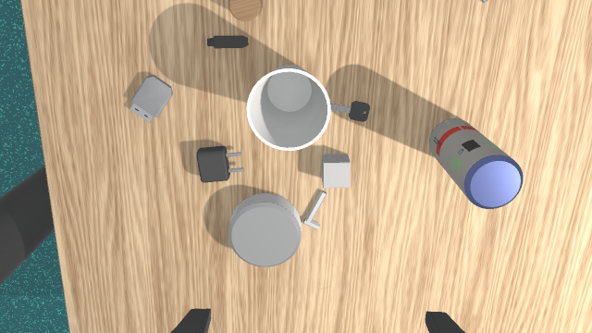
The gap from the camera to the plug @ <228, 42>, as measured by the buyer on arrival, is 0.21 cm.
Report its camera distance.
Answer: About 52.7 cm, going by the photo. Is 0.21 cm a typo?
